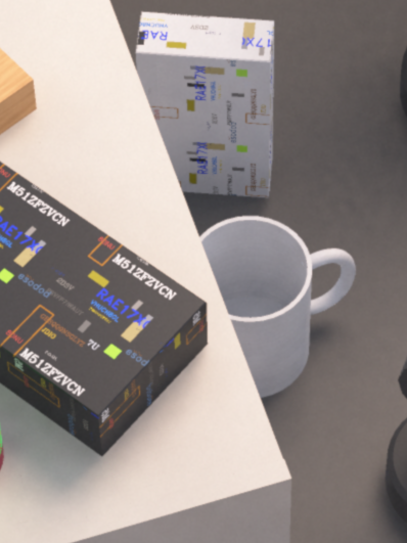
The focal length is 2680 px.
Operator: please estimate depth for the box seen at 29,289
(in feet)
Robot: 5.1
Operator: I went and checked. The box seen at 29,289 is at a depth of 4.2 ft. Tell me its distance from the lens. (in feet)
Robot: 4.2
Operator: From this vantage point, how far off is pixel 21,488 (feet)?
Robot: 4.2
